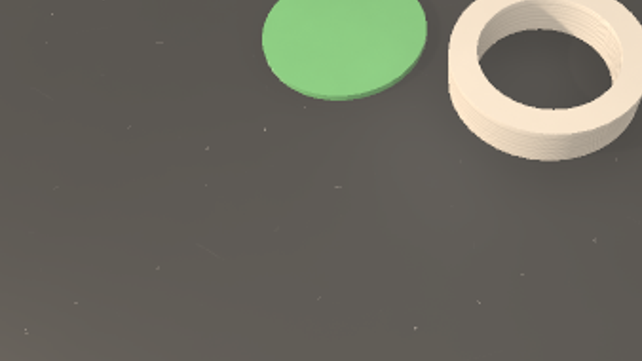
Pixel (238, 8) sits 16.4 inches from the camera.
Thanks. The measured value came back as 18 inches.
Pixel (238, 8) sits 18 inches from the camera.
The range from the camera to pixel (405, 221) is 14 inches.
